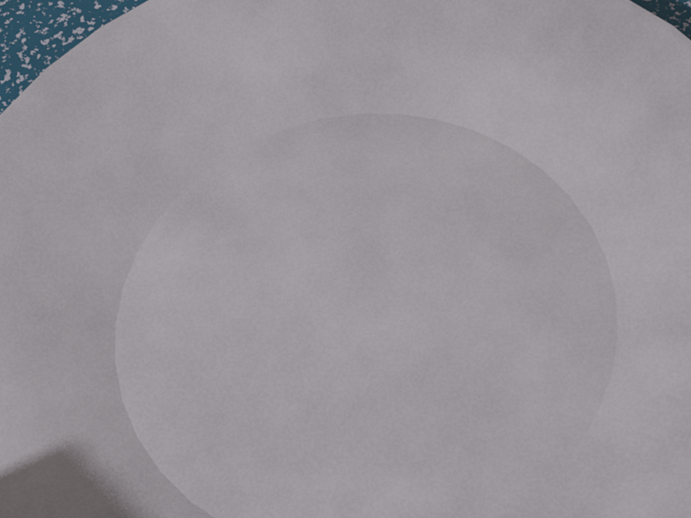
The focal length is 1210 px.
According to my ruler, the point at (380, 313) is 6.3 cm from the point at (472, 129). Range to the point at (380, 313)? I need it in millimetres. around 310mm
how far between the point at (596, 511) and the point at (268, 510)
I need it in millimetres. around 76mm
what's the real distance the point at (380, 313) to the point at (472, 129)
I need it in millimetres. 63mm
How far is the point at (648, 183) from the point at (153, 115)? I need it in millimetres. around 137mm
